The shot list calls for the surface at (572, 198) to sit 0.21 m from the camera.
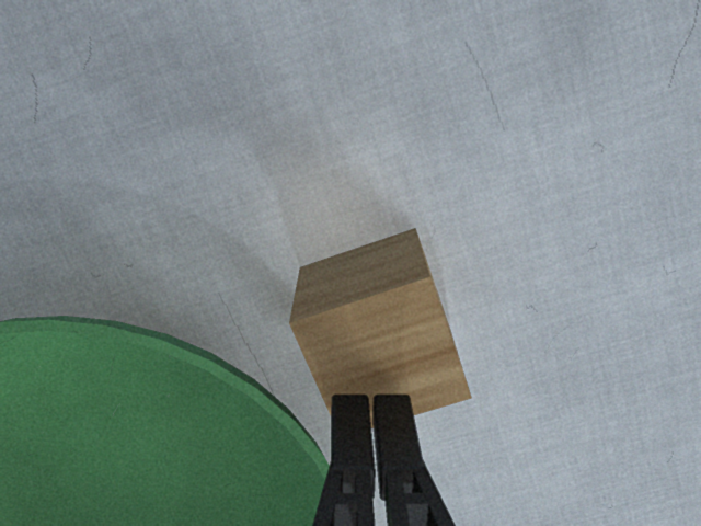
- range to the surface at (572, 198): 0.18 m.
